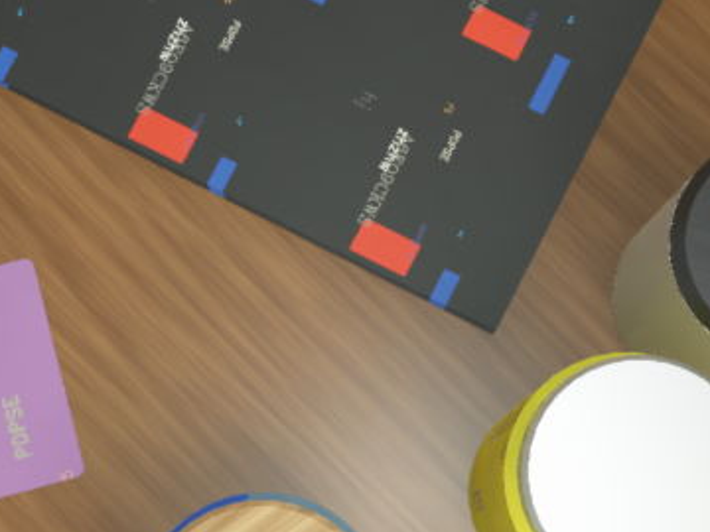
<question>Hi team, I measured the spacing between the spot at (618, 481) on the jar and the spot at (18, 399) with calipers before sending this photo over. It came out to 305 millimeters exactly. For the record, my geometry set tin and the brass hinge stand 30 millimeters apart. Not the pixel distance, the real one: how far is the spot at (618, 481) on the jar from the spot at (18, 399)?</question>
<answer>305 millimeters.</answer>
